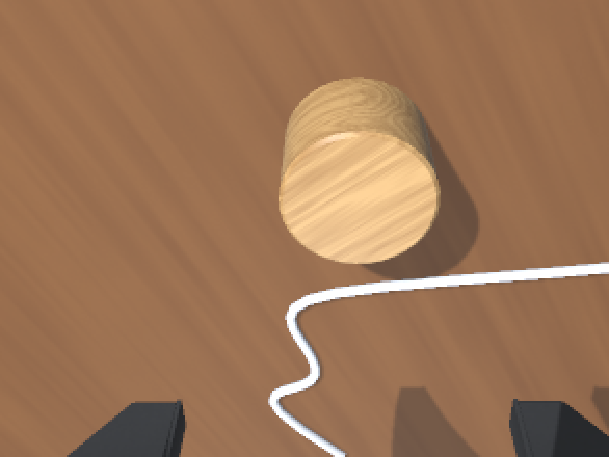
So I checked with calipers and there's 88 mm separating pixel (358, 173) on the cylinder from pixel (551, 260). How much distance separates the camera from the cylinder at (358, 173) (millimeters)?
181
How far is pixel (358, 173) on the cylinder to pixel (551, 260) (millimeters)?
88
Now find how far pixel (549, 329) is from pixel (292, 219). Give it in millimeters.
113
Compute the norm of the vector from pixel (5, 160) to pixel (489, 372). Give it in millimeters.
175
